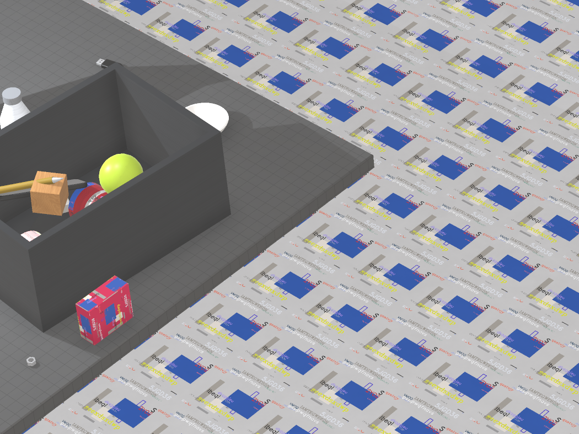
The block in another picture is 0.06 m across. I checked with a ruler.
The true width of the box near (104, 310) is 0.09 m.
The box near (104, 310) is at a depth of 4.49 m.
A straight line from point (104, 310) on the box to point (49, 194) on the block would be 0.21 m long.
